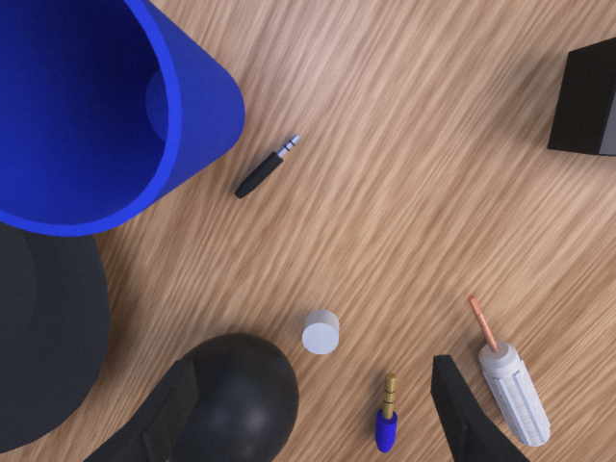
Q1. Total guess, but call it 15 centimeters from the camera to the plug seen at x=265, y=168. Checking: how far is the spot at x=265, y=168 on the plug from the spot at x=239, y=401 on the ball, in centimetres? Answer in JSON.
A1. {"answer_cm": 10.3}

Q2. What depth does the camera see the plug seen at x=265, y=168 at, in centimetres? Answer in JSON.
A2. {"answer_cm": 16.5}

